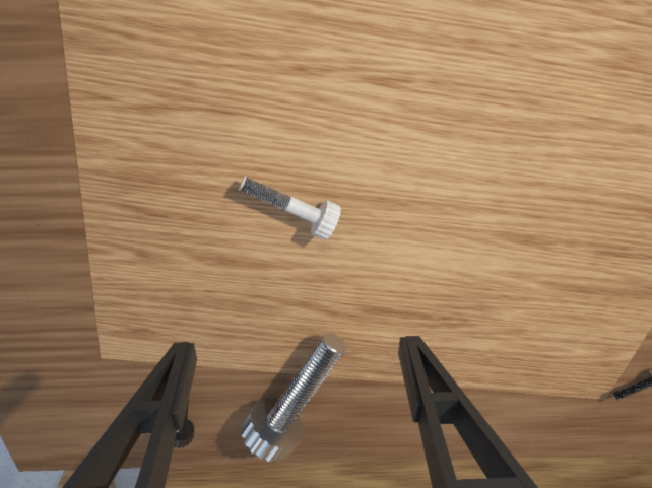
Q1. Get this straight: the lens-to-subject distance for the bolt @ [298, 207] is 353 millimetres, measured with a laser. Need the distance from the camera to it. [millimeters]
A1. 353 millimetres

